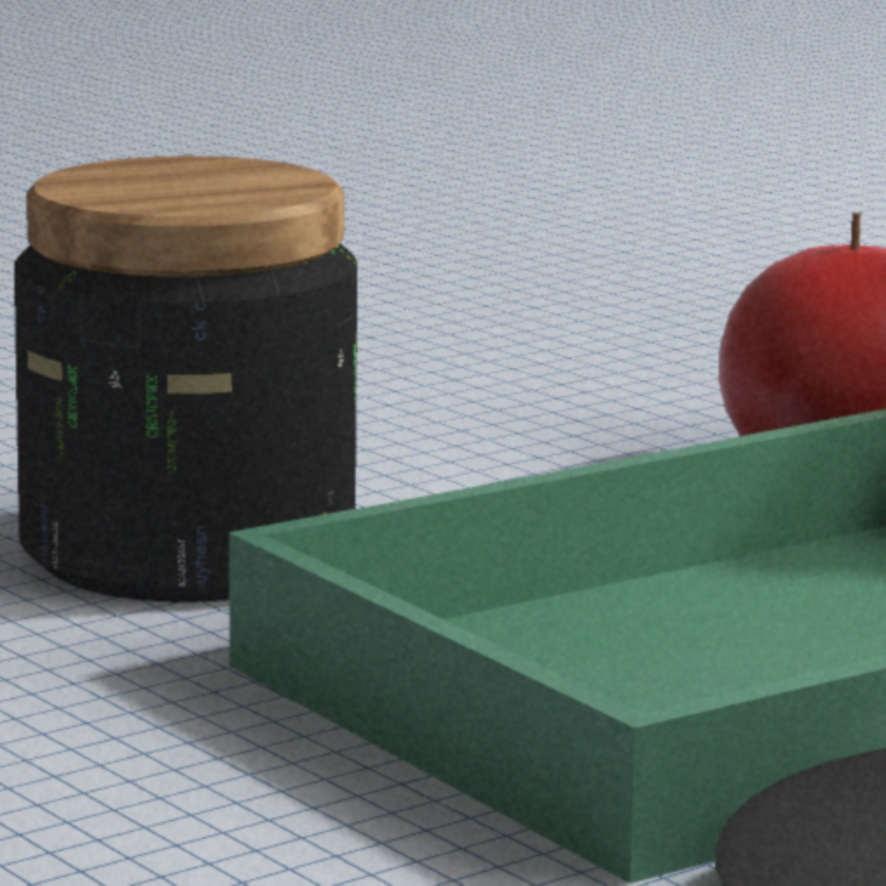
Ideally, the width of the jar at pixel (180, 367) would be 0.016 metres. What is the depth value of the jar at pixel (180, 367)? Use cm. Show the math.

True size ~ 8.5 cm
Edge pixels: (16, 378), (356, 378)
Apparent size = 356 - 16 = 340 px
Focal length ~ 3390 px
Distance = focal length * true size / apparent size = 3390 * 8.5 / 340 = 84.8 cm
